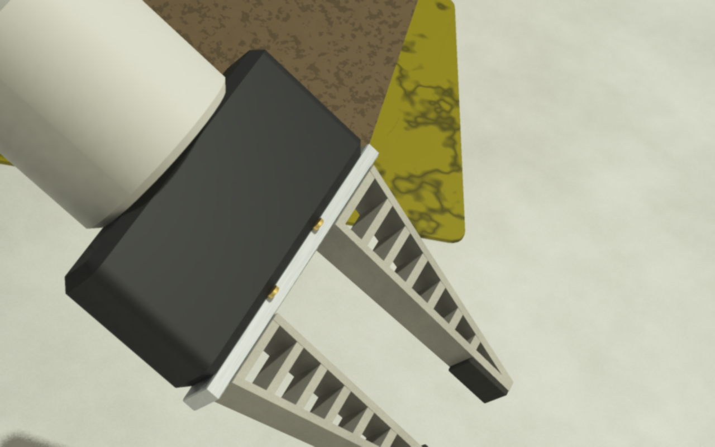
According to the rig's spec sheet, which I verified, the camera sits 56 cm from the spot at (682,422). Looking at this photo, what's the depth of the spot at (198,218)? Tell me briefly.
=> The spot at (198,218) sits 37.5 cm from the camera.
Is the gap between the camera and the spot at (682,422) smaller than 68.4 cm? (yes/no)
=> yes
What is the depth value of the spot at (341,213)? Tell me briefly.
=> The spot at (341,213) sits 40.3 cm from the camera.
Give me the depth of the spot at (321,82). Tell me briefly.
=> The range from the camera to the spot at (321,82) is 55 cm.
